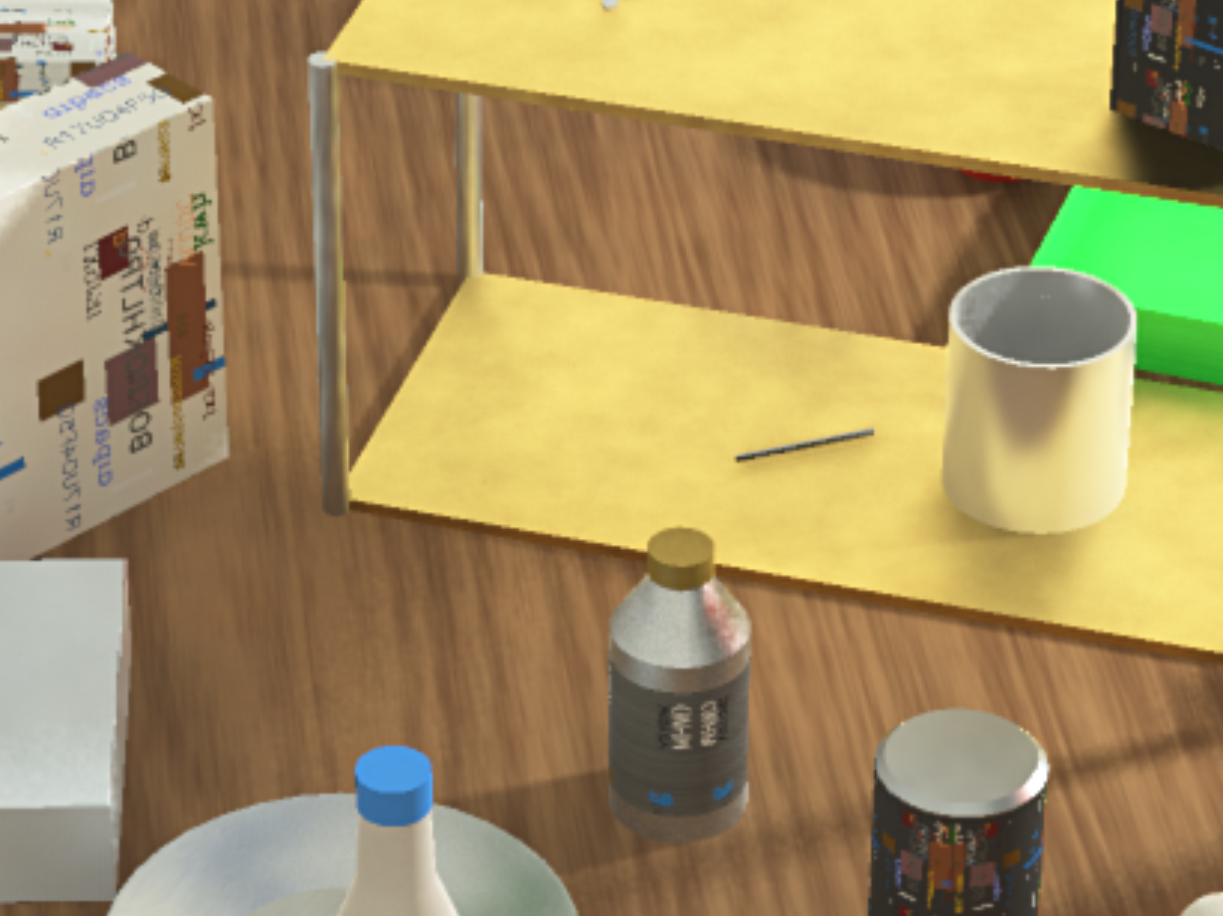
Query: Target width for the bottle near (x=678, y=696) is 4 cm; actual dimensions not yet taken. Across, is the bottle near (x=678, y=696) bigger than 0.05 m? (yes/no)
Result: Yes.
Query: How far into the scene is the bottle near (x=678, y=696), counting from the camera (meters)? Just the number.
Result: 2.35
